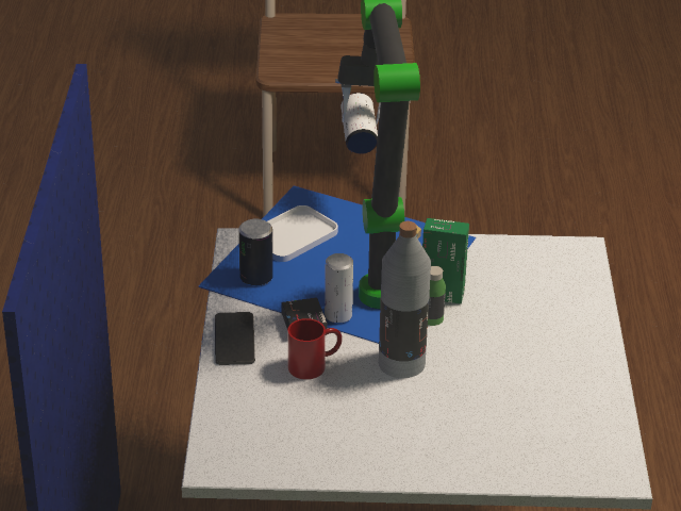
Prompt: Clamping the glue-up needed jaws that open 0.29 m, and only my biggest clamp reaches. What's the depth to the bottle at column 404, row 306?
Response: 3.06 m

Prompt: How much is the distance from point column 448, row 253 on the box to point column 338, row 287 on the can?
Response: 0.23 m

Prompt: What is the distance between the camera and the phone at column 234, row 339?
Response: 3.23 m

